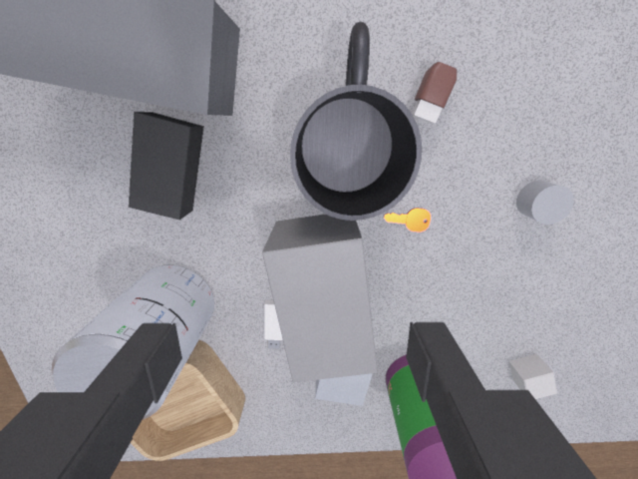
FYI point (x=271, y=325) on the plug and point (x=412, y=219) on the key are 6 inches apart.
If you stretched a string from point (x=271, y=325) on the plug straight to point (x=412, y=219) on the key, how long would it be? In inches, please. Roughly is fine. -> 6 inches
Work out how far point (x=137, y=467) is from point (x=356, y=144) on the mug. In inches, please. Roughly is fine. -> roughly 60 inches
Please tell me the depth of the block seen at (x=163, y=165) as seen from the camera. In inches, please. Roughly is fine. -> roughly 9 inches
